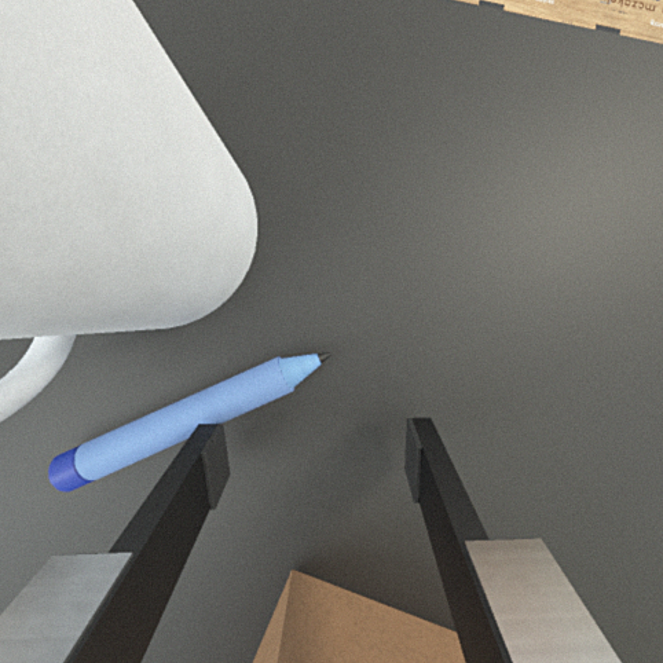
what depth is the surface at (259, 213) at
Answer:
135mm
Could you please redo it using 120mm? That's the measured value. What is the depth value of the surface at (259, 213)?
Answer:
120mm
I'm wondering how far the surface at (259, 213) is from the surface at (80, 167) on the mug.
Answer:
83mm
